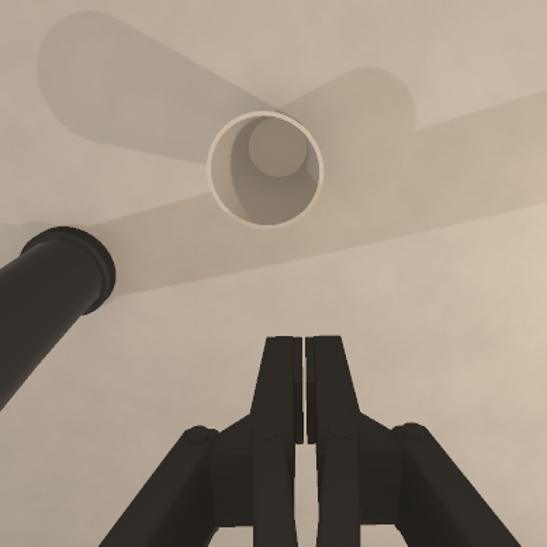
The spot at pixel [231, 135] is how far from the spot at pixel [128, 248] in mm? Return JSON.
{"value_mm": 189}
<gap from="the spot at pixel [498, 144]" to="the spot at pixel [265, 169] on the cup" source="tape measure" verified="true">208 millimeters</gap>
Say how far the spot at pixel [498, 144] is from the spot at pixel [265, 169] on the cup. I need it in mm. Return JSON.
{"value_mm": 208}
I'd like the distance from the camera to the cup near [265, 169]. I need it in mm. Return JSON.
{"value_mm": 489}
